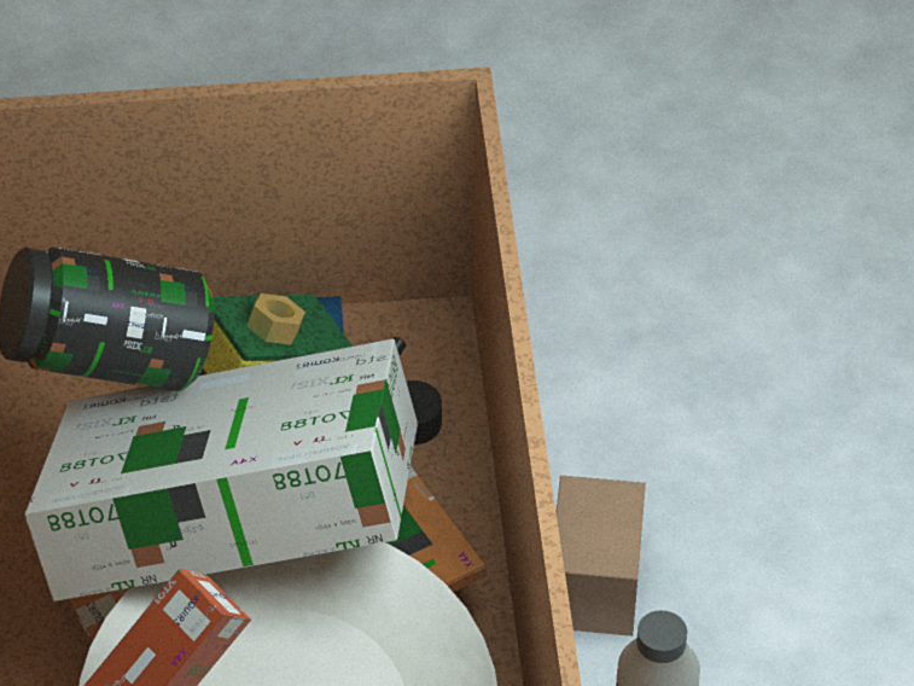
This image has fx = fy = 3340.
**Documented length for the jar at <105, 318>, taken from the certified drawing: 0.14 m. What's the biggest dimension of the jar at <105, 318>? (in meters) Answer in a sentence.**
It's 0.14 m long.

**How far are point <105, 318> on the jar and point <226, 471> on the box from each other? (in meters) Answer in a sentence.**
It comes to 0.14 m.

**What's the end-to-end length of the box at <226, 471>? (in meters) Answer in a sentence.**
It's 0.26 m long.

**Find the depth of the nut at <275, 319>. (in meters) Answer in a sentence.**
The camera is 2.28 m from the nut at <275, 319>.

